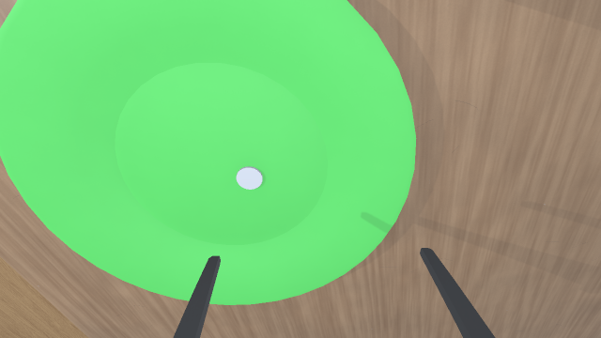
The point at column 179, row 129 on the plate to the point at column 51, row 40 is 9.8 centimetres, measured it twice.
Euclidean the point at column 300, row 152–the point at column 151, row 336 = 38.5 centimetres
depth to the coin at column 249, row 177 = 26.2 centimetres
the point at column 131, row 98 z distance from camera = 22.2 centimetres
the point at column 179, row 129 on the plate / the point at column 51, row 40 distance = 9.8 centimetres
